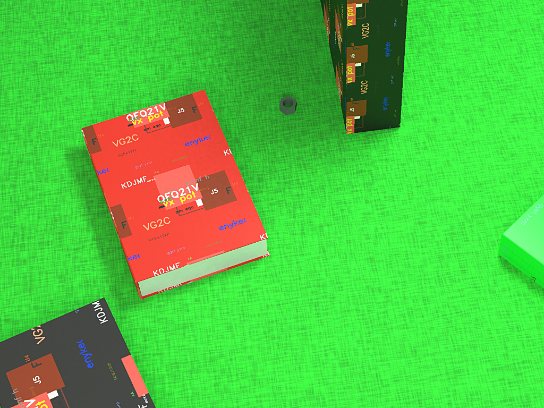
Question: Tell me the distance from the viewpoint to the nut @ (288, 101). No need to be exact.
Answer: 129 cm

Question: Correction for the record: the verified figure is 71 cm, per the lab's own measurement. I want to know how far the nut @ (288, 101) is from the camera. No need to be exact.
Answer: 71 cm

